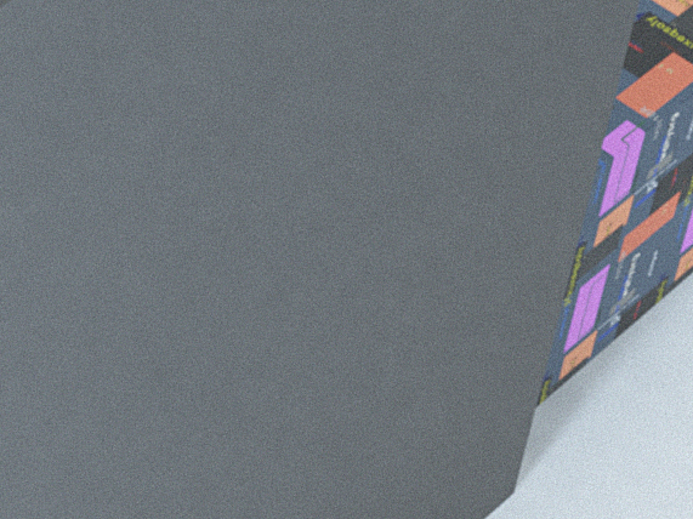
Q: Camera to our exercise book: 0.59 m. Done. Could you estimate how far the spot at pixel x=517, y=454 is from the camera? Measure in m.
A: 1.39
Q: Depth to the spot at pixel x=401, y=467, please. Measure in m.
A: 1.27
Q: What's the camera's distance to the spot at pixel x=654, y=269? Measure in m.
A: 1.48
